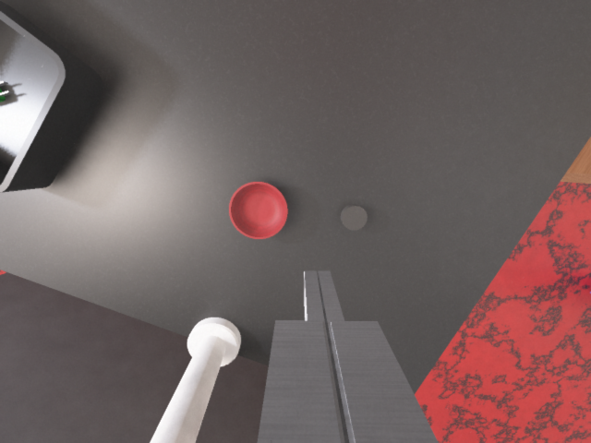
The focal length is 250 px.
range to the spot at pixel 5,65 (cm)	34.6
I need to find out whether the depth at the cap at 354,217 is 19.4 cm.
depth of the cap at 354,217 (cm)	39.2
